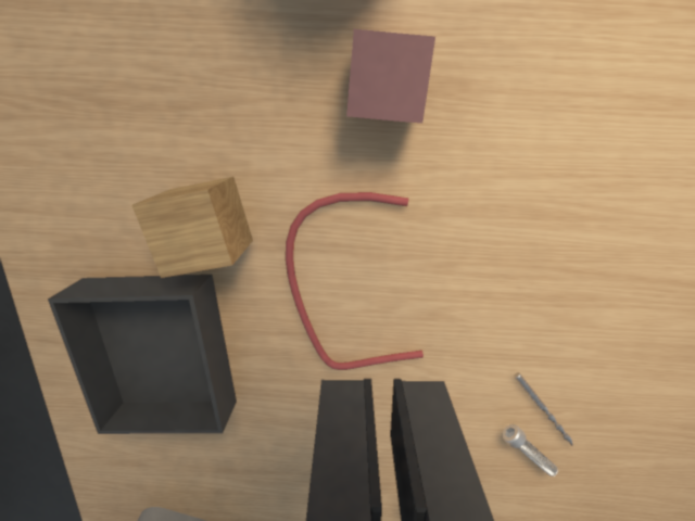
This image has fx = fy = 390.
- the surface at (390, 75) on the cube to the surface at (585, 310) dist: 168 millimetres
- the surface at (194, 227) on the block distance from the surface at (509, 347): 185 millimetres
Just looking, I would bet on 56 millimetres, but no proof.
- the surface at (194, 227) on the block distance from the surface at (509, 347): 185 millimetres
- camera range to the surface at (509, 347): 228 millimetres
